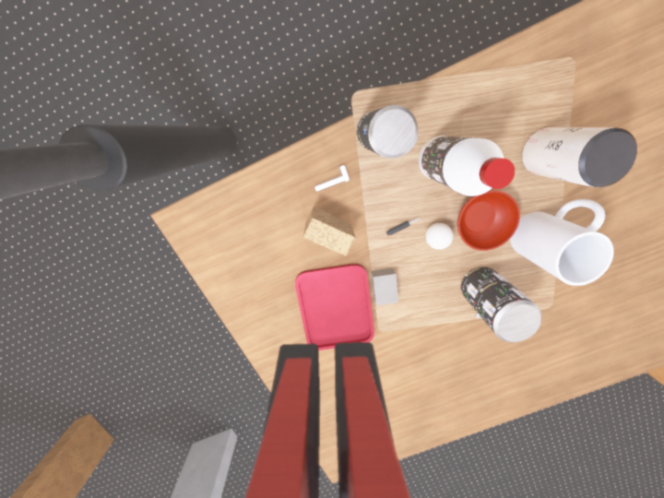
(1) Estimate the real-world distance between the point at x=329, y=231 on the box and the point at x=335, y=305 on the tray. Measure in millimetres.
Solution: 169
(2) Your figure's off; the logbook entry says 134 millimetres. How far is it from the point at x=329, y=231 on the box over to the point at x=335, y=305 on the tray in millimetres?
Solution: 134
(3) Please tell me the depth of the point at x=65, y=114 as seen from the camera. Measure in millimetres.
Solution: 811
